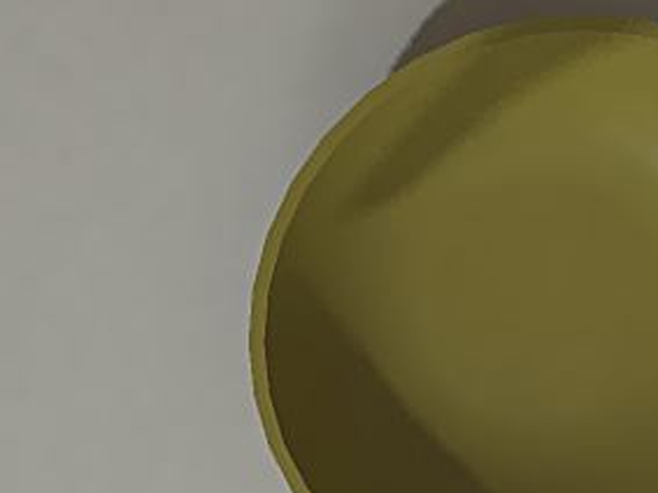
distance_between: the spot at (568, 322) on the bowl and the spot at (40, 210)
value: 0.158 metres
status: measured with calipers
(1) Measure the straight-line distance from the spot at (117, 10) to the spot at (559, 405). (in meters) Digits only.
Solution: 0.174
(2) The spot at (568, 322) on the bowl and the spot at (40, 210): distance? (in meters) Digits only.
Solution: 0.158
